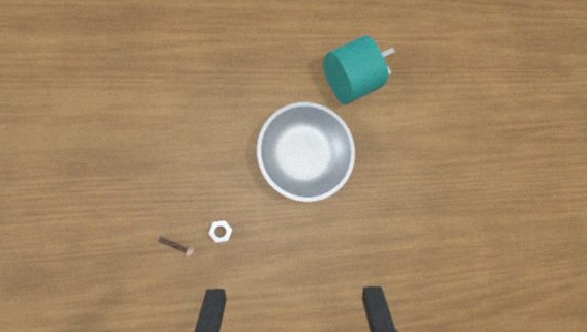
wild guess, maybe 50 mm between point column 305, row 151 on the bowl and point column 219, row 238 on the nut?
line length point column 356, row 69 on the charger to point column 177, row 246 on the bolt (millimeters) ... 205
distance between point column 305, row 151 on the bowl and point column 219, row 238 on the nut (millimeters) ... 106
